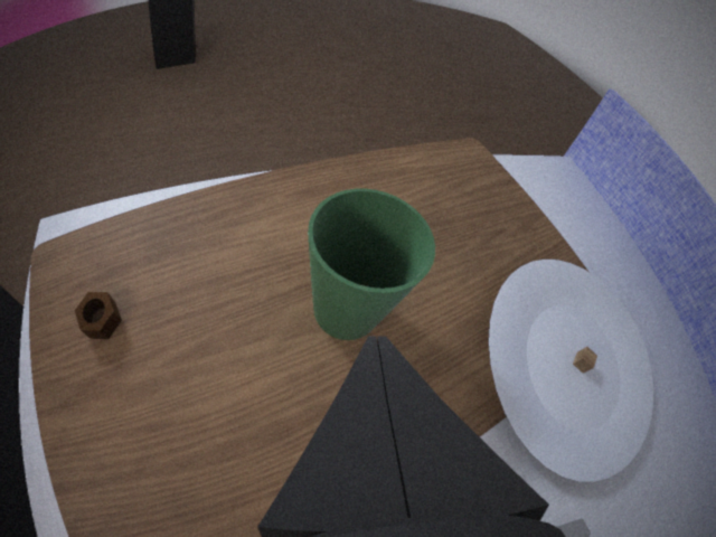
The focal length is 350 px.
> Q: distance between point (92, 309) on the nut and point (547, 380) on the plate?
458 millimeters
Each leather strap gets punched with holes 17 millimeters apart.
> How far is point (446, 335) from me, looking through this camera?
329 millimeters
